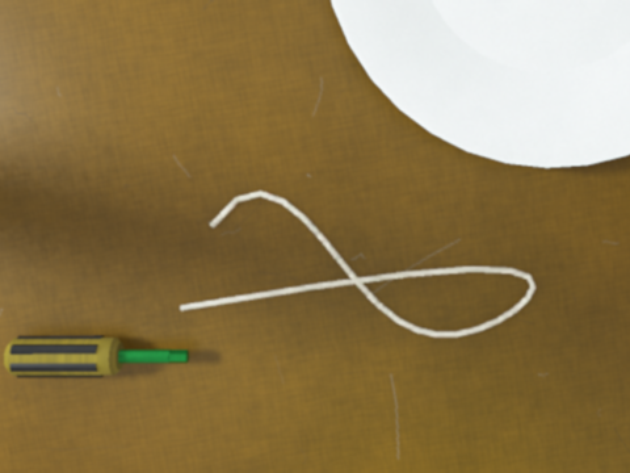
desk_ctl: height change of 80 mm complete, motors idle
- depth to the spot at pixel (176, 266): 400 mm
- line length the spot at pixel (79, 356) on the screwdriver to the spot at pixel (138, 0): 202 mm
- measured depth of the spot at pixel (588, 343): 394 mm
